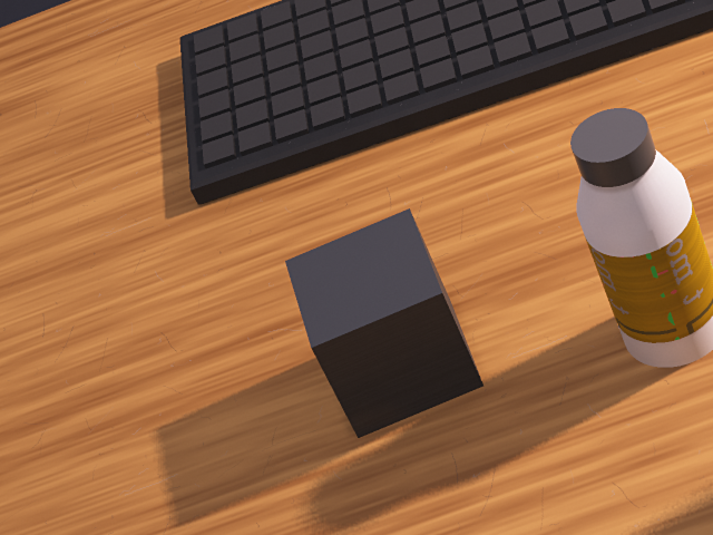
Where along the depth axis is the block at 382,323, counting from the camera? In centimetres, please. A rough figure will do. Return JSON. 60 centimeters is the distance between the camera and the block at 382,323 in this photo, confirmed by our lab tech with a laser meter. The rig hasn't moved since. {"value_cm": 60}
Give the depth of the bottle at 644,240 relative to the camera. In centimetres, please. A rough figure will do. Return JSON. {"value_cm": 57}
